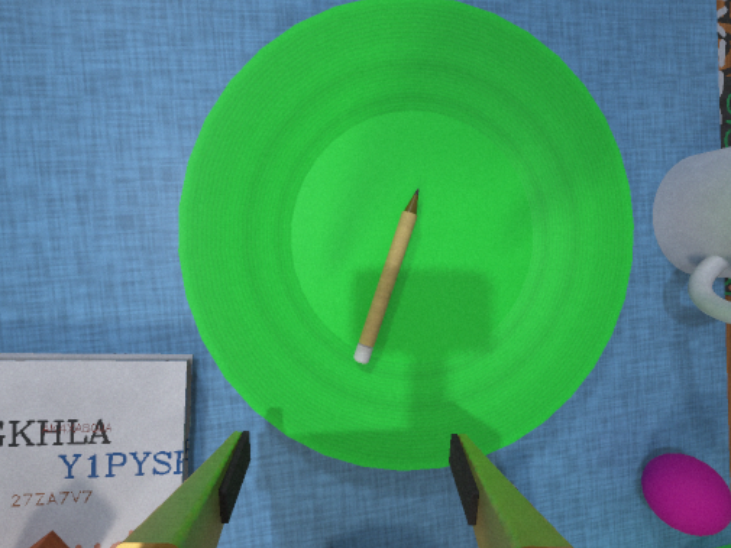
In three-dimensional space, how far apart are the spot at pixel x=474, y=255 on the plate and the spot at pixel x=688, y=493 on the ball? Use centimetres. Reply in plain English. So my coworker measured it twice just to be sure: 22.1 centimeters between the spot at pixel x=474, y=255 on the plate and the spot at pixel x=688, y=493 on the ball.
The straight-line distance between the spot at pixel x=474, y=255 on the plate and the spot at pixel x=688, y=493 on the ball is 22.1 centimeters.
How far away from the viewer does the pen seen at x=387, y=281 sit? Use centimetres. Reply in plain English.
The distance from the camera to the pen seen at x=387, y=281 is 26.9 centimeters.
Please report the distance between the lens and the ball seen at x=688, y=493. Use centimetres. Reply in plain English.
The depth at the ball seen at x=688, y=493 is 29.3 centimeters.
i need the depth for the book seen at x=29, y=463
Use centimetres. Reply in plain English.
Seen from the camera, the book seen at x=29, y=463 lies at a depth of 23.6 centimeters.
